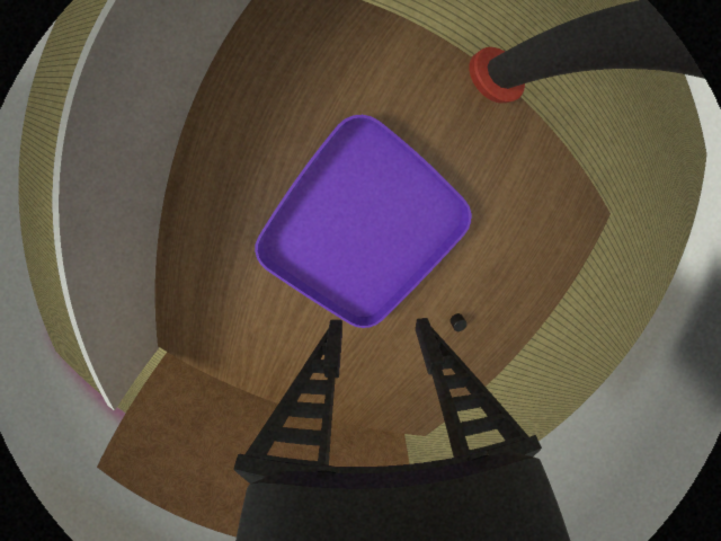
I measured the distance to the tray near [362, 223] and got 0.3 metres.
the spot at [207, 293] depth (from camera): 0.34 metres
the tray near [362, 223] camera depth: 0.3 metres
